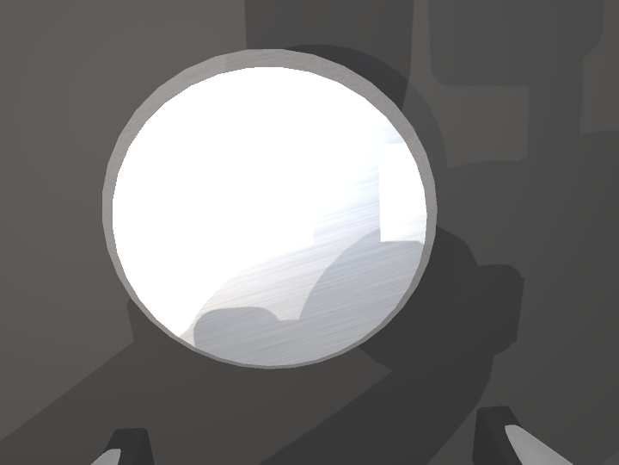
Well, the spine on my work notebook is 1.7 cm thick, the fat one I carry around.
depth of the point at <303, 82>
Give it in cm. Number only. 9.4
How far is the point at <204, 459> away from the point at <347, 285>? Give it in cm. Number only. 11.1
